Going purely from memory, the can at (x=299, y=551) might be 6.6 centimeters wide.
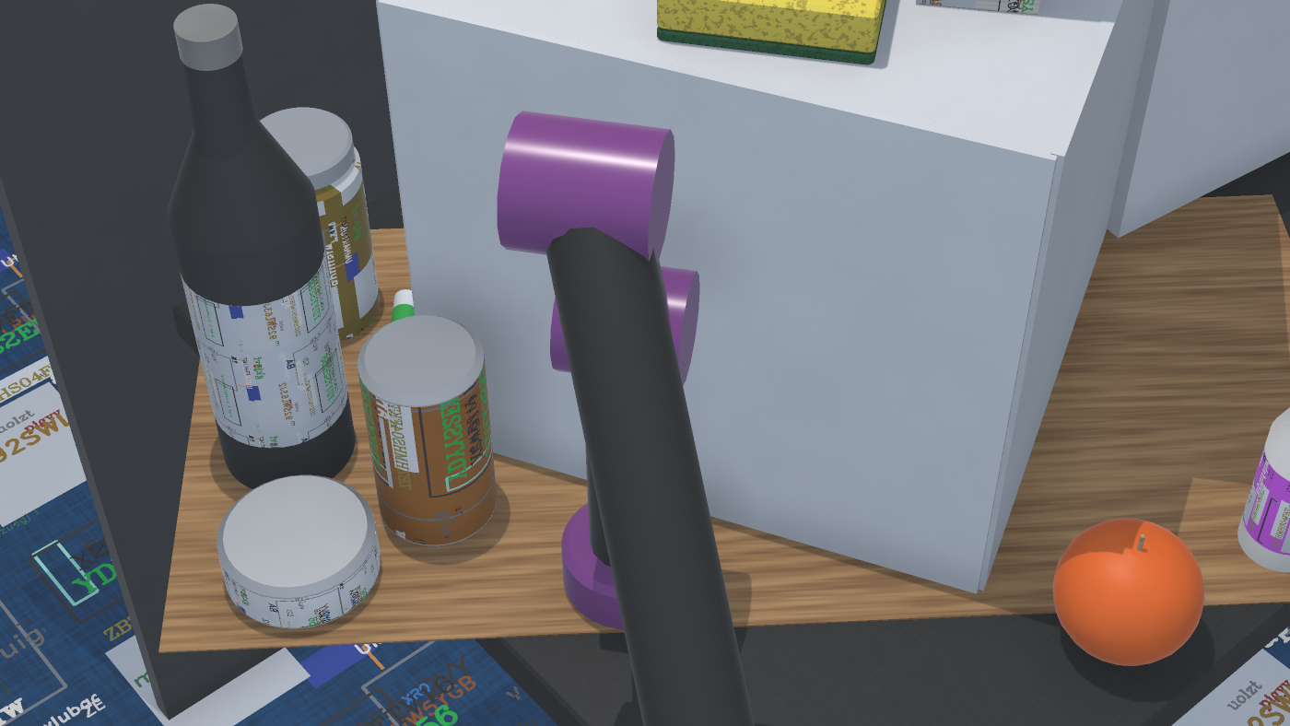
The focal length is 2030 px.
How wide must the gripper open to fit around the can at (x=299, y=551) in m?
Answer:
about 0.083 m
